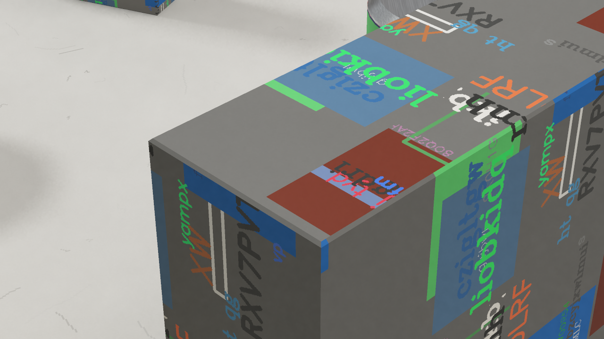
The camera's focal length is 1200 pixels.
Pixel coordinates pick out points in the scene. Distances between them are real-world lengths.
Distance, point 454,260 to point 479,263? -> Approximately 13 millimeters.
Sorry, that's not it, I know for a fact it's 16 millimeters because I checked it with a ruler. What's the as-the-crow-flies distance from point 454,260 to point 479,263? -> 16 millimeters.
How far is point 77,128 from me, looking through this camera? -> Approximately 747 millimeters.
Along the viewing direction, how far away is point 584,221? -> Approximately 427 millimeters.
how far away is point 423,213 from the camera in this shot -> Approximately 344 millimeters.
